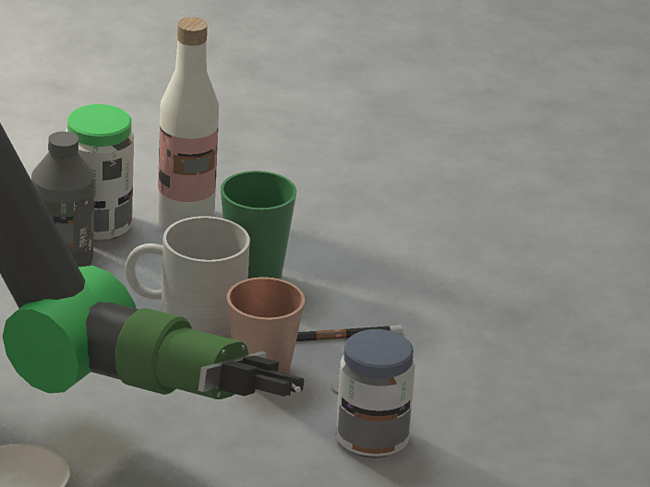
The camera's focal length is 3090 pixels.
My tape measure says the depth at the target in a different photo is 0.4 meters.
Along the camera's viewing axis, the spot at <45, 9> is 3.6 meters out.
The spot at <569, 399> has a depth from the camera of 3 meters.
